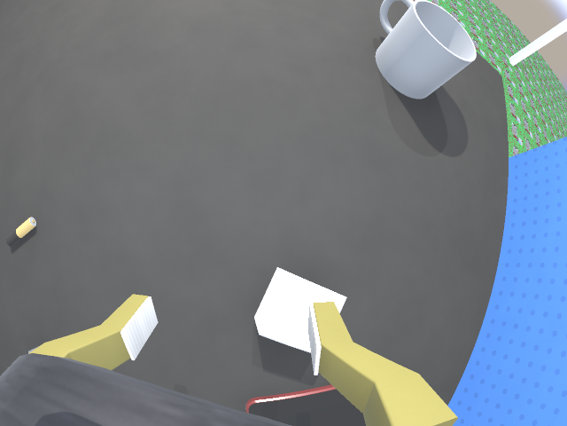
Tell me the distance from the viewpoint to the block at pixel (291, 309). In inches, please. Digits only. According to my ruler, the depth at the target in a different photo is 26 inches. 6.3
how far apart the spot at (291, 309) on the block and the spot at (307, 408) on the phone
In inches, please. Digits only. 4.6
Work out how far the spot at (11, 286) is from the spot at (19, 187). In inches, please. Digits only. 4
